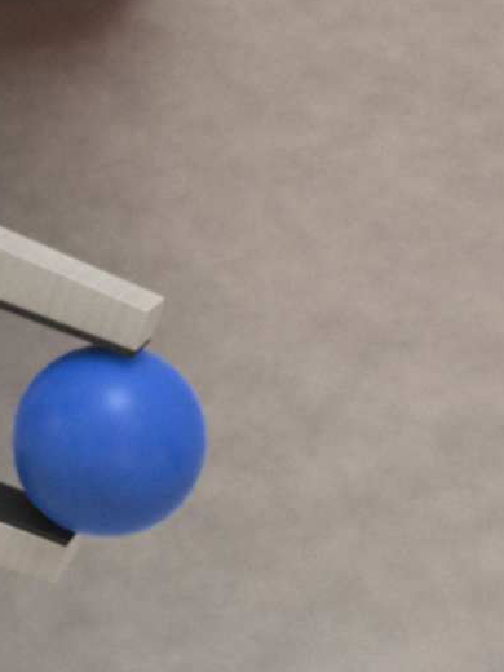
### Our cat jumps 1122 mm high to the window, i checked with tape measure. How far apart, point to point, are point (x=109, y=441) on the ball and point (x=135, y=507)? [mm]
15 mm

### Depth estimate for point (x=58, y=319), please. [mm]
322 mm

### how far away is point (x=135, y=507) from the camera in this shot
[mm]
320 mm

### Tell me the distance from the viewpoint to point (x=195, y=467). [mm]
328 mm

